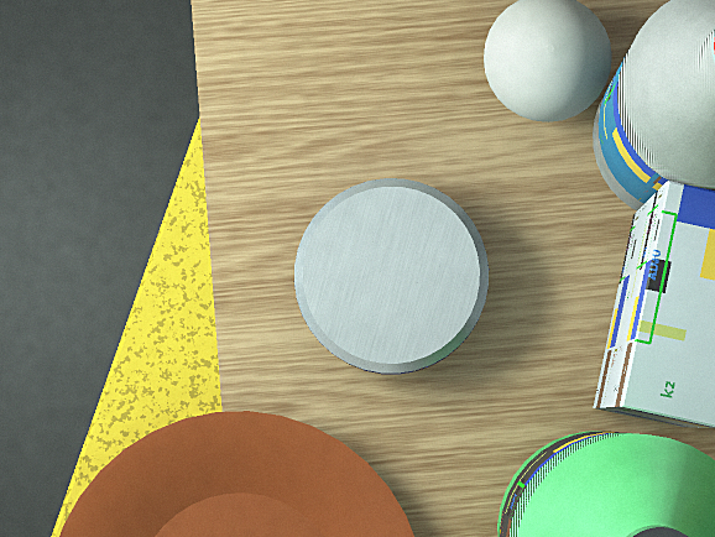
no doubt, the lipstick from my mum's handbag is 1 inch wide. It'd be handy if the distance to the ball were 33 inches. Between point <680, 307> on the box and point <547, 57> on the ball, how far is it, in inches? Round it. 6 inches
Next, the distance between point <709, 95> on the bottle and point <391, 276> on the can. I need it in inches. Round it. 9 inches
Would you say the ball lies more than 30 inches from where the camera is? yes
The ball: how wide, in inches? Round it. 2 inches
